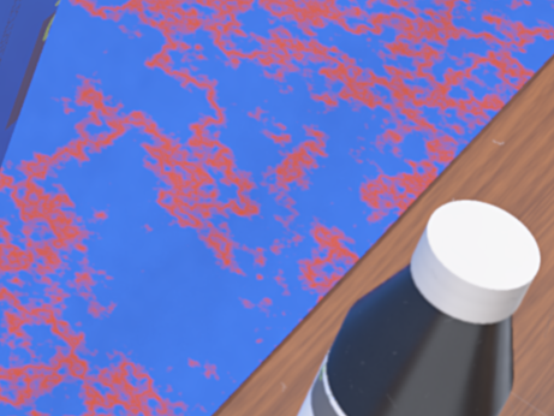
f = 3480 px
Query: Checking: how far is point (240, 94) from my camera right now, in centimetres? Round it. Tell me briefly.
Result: That's 238 centimeters.
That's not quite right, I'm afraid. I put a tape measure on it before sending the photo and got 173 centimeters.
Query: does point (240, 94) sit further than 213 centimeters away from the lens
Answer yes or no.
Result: No.
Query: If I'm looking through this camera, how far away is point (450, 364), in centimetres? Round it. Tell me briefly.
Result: Depth: 64 centimeters.
